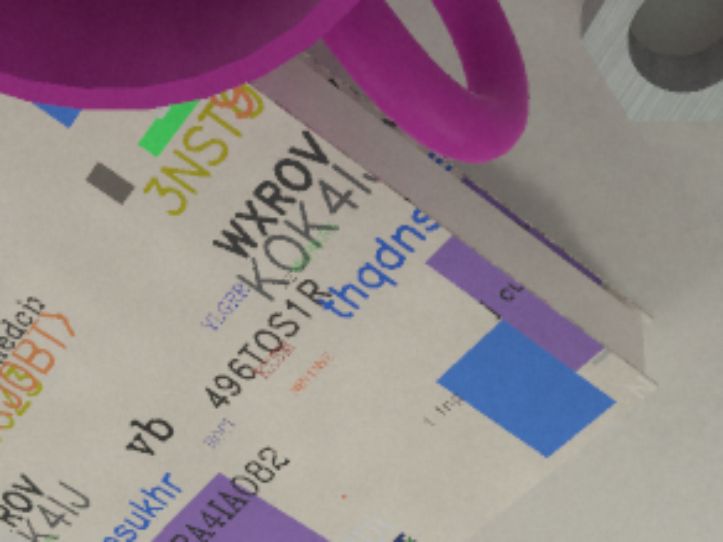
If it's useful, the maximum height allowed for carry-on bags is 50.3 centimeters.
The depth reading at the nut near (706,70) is 20.1 centimeters.
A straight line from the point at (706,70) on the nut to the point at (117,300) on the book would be 12.7 centimeters long.
